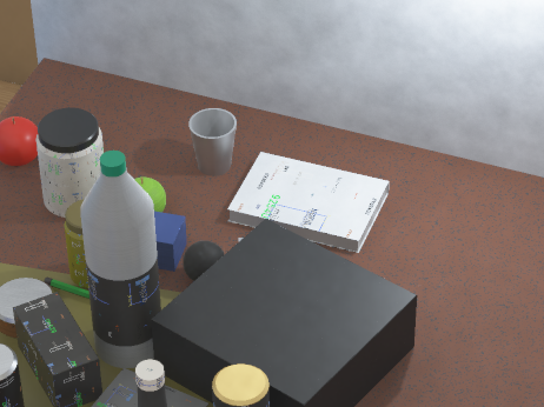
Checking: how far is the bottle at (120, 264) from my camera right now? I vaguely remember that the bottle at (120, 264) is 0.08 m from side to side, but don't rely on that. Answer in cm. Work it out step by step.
Real size ~ 8.5 cm
Opposite edges: (86, 261), (157, 256)
Apparent size = sqrt((157 - 86)**2 + (261 - 256)**2) = 71 px
Focal length ~ 1930 px
Depth = focal length * real size / apparent size = 1930 * 8.5 / 71 = 231.1 cm
